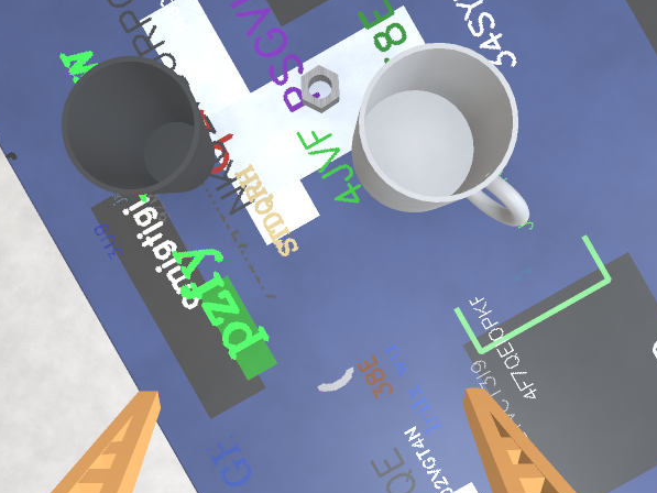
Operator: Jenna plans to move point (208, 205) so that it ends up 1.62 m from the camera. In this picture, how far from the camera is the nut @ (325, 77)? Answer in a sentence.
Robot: Relative to the camera, the nut @ (325, 77) sits at a depth of 0.36 m.
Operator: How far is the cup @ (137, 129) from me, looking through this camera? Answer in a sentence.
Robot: The distance between the lens and the cup @ (137, 129) is 0.35 m.
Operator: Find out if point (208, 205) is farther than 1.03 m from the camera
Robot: No.
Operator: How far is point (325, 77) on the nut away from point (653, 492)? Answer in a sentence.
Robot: In the real scene, point (325, 77) on the nut and point (653, 492) are separated by 0.37 m, point to point.
